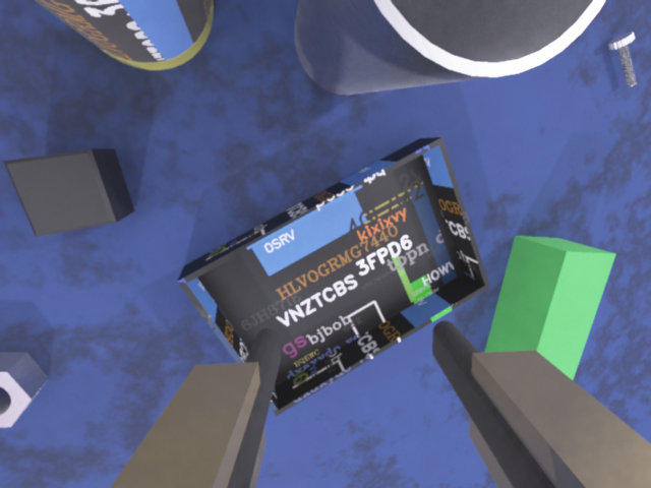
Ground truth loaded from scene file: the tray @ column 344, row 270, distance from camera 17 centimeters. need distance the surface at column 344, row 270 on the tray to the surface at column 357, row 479 14.7 centimeters
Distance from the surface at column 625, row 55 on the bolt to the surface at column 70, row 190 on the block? 26.2 centimeters
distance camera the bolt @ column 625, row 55 17.4 centimeters
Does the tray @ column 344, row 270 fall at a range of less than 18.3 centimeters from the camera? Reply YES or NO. YES
